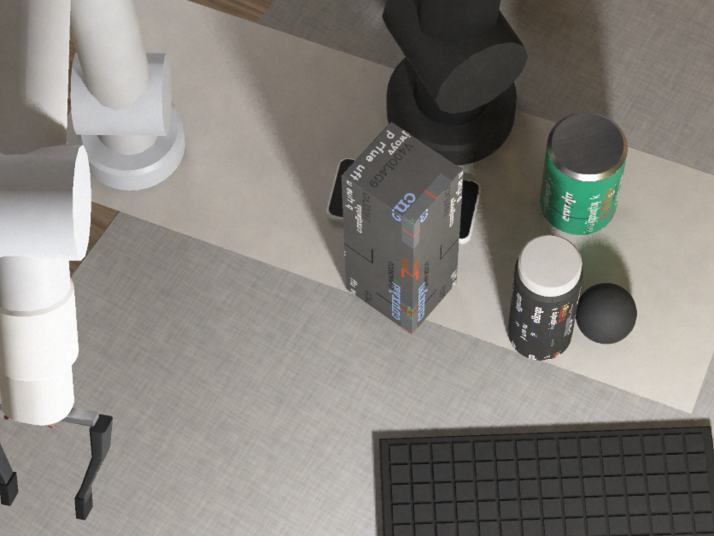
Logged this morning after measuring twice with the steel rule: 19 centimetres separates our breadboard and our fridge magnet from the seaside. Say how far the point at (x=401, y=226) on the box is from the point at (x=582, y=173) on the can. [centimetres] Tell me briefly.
Straight line: 21 centimetres.
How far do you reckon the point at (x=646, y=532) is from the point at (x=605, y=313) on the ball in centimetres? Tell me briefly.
Somewhere around 20 centimetres.
